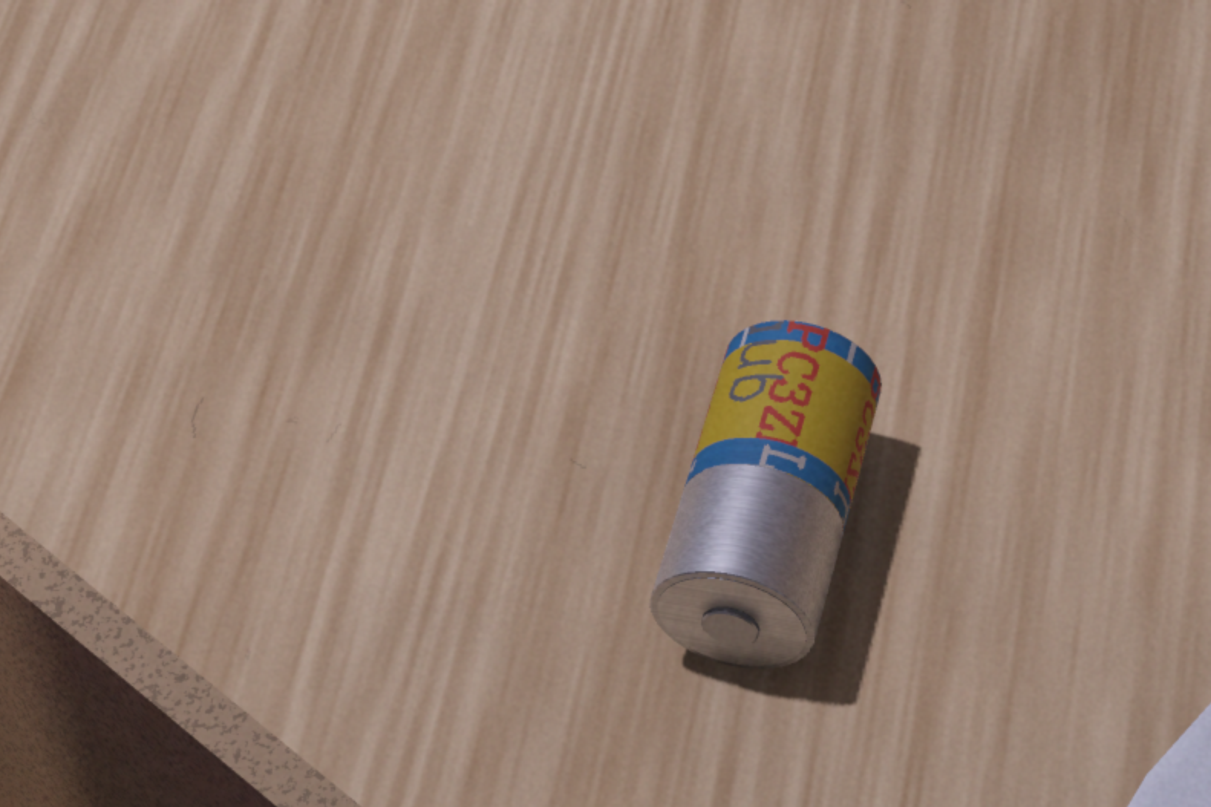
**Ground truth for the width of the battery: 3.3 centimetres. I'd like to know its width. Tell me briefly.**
The true width of the battery is 3.3 centimetres.

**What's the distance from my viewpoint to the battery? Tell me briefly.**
Seen from the camera, the battery lies at a depth of 55.2 centimetres.

